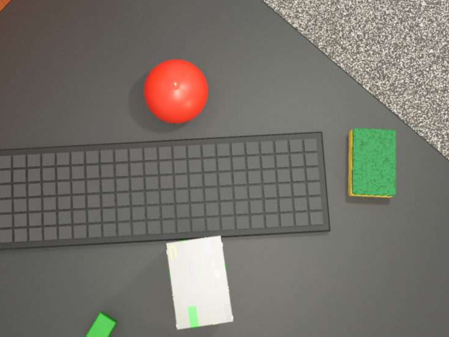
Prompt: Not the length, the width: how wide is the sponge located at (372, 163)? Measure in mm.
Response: 60

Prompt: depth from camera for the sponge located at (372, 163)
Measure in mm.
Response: 1135

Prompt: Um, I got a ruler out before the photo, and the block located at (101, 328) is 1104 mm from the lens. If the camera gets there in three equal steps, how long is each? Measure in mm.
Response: 368

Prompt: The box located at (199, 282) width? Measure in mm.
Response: 62

